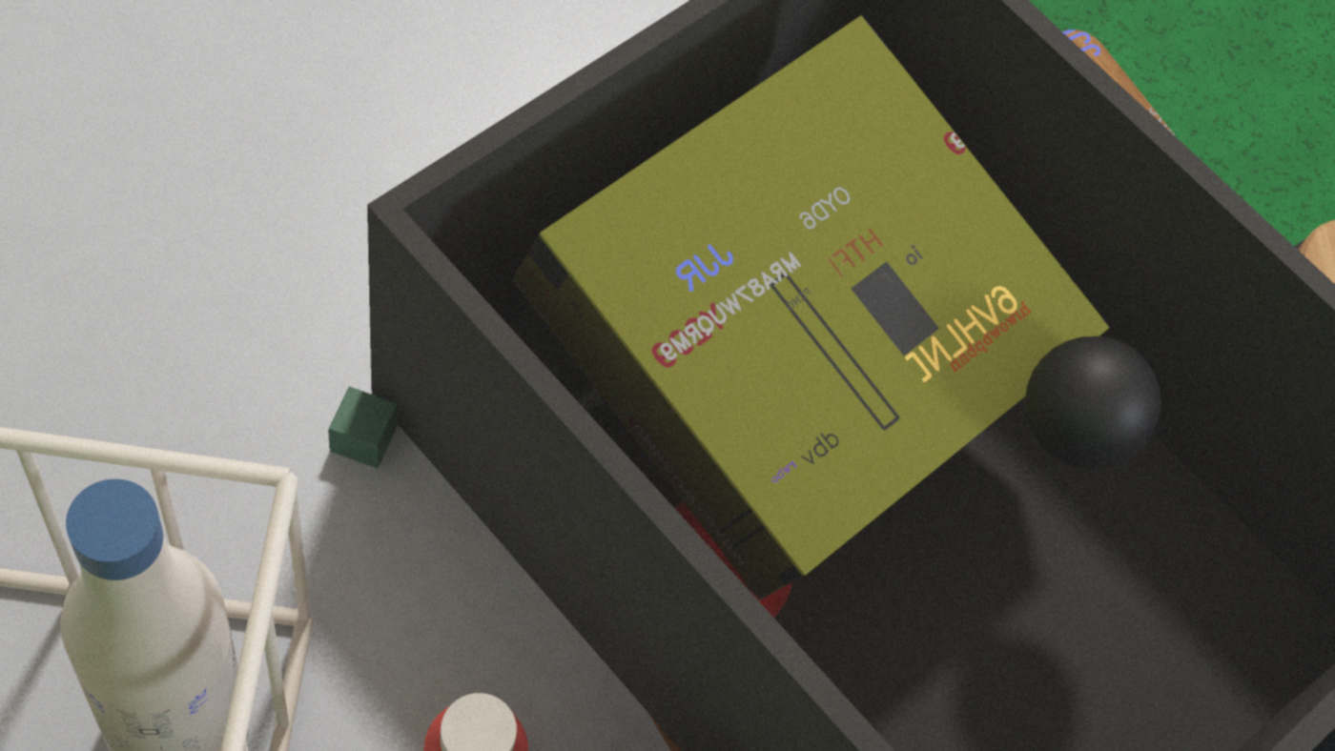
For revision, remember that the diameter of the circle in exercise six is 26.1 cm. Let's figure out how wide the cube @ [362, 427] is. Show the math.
Distance from the camera ≈ 91.6 cm
Edge pixels: (334, 416), (391, 437)
Size in the image = √((391 - 334)² + (437 - 416)²) = 61 px
Focal length ≈ 1990 px
Actual size = distance from the camera × size in the image / focal length = 91.6 × 61 / 1990 = 2.8 cm
